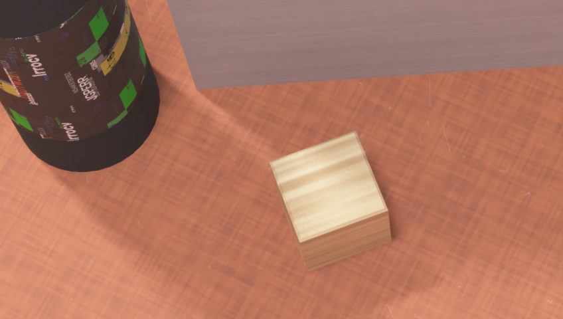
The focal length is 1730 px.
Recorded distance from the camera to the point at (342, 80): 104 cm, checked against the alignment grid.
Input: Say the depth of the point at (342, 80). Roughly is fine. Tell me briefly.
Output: It's 104 cm away.
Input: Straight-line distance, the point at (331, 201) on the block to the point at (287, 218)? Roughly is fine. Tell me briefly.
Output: Straight line: 5 cm.
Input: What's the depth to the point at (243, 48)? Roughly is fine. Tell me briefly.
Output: That's 100 cm.
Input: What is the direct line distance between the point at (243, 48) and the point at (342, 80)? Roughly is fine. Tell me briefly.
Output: Straight line: 7 cm.
